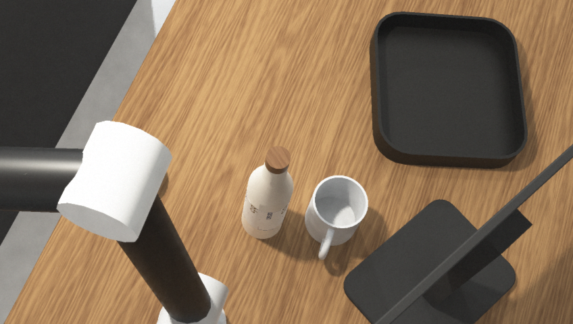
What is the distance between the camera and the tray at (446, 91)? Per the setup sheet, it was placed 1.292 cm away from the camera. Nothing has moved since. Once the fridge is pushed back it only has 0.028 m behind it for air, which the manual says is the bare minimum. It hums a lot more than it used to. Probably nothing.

Roughly 1.292 m. The 1.292 cm figure must have the wrong number or unit.

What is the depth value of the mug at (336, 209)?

1.19 m

